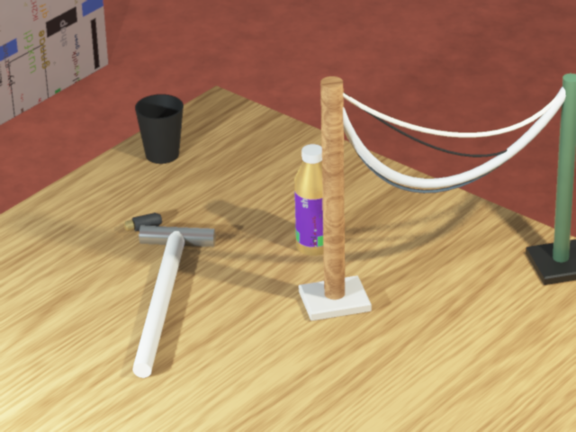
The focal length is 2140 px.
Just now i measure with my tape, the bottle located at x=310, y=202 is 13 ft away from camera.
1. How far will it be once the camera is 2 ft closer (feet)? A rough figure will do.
11
